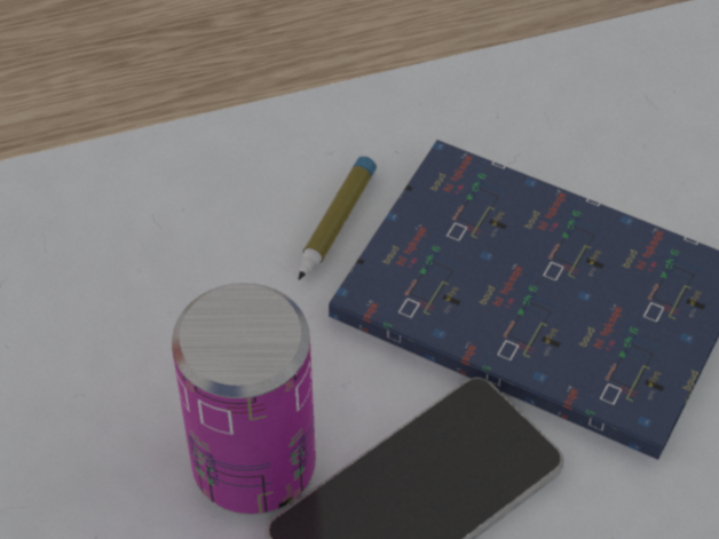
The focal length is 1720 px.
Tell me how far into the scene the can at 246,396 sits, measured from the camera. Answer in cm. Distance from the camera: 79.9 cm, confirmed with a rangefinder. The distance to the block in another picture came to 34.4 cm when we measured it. 79.9 cm
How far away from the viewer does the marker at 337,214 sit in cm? 99.7 cm
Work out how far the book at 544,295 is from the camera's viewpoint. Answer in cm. 96.2 cm
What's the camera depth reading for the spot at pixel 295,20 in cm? 221 cm
